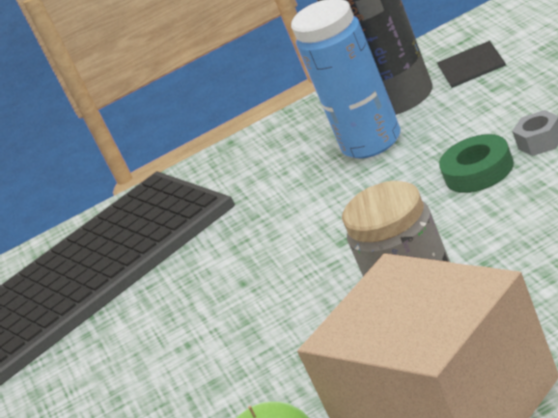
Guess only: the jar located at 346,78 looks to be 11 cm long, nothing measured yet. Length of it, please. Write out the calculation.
Distance from the camera ~ 146.8 cm
Opposite edges: (315, 3), (376, 154)
Span in pixels = sqrt((376 - 315)**2 + (154 - 3)**2) = 163 px
Focal length ~ 1570 px
Actual span = distance from the camera * span in pixels / focal length = 146.8 * 163 / 1570 = 15.2 cm
